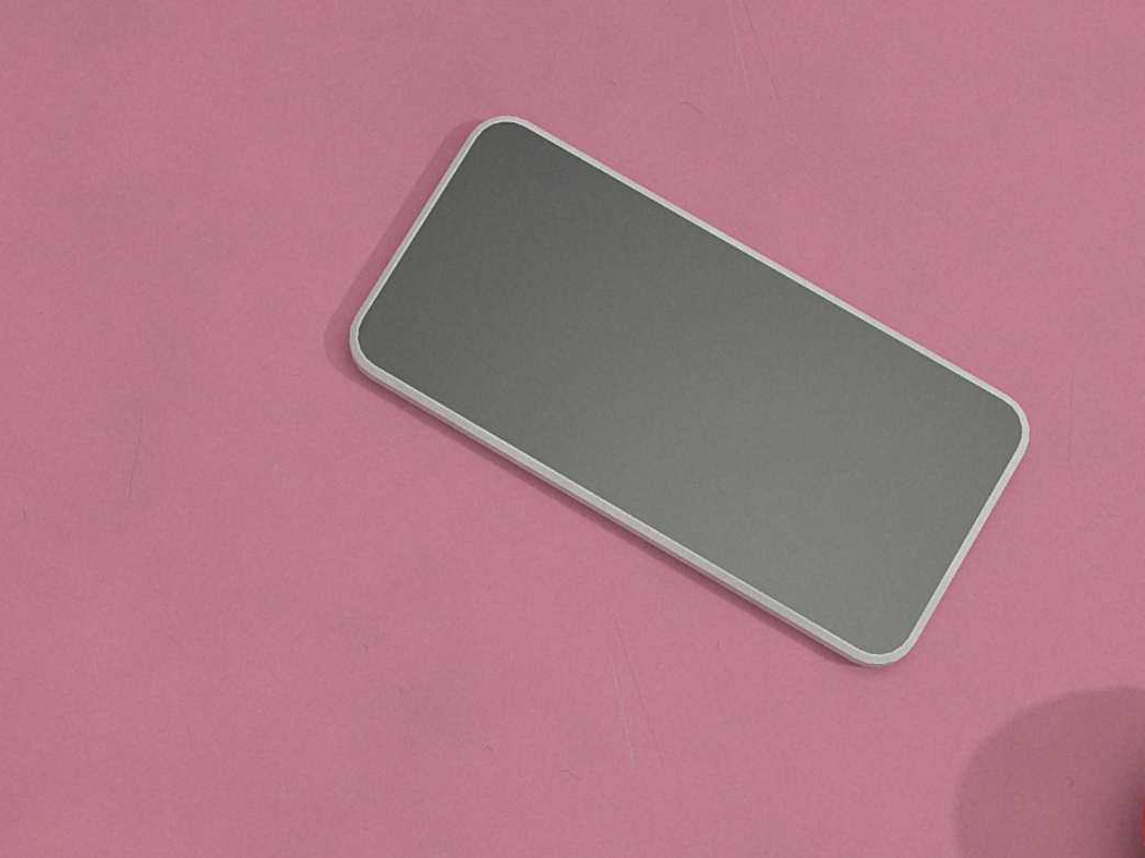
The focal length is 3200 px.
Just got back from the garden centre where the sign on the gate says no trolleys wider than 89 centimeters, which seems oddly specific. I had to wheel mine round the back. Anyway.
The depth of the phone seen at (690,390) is 76 centimeters.
